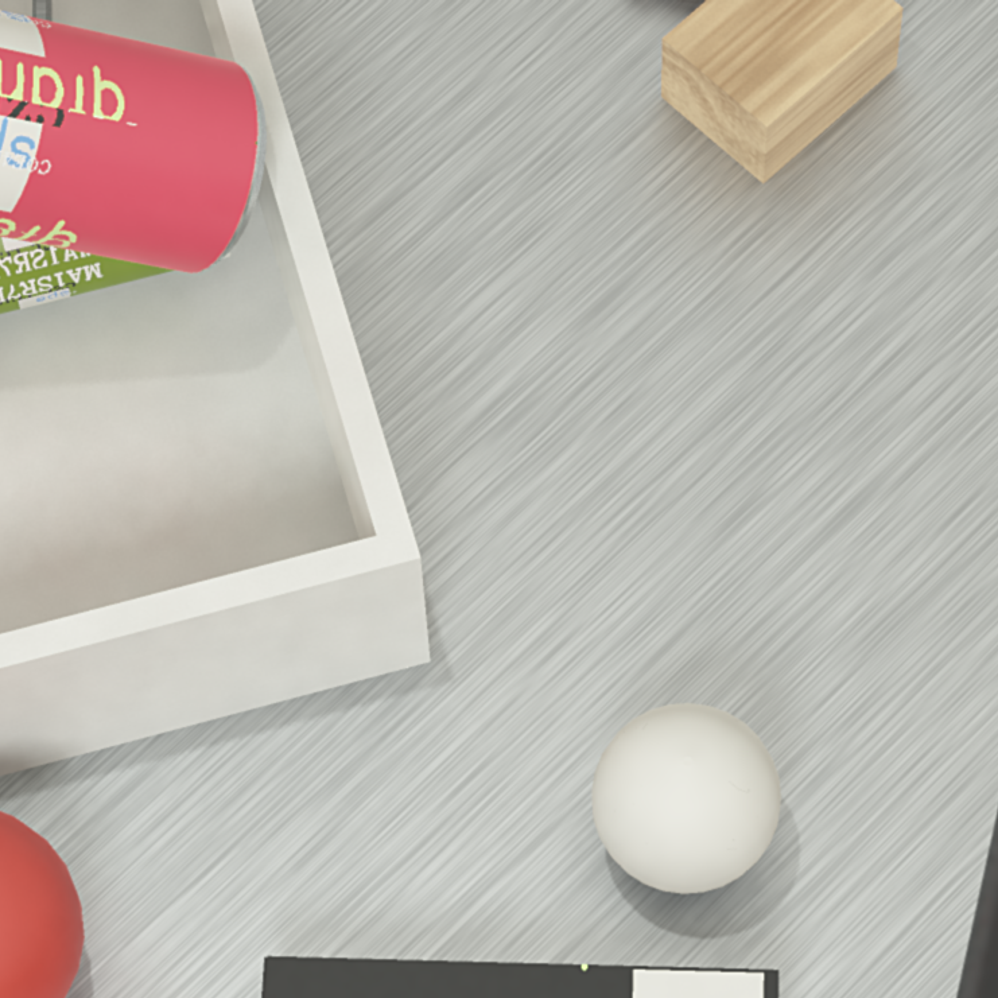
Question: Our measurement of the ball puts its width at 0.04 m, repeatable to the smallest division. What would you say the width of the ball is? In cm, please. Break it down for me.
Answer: True span = 4.0 cm (given)
No estimate is needed, so the answer is 4.0 cm.
